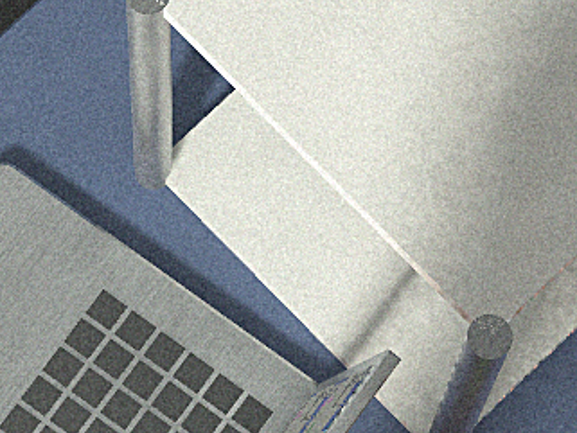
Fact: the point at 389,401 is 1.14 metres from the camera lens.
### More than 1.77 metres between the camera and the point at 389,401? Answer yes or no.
no

